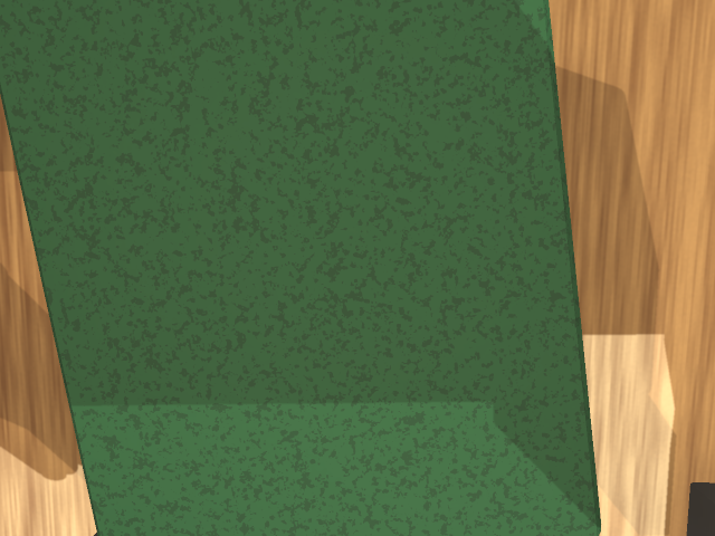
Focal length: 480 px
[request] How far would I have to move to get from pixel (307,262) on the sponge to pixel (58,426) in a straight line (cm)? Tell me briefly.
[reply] Measured in 3D, the distance from pixel (307,262) on the sponge to pixel (58,426) is 7 cm.
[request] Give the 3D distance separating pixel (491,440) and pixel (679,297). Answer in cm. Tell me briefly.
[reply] Measured point to point, pixel (491,440) and pixel (679,297) are 5.4 cm apart.
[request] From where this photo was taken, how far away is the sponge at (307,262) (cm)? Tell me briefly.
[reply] The distance between the lens and the sponge at (307,262) is 5.4 cm.
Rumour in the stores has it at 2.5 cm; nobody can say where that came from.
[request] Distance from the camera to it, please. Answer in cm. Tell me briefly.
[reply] Seen from the camera, the sponge at (307,262) lies at a depth of 5.4 cm.
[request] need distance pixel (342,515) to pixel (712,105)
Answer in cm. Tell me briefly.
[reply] The vector from pixel (342,515) to pixel (712,105) has a length of 8.8 cm.
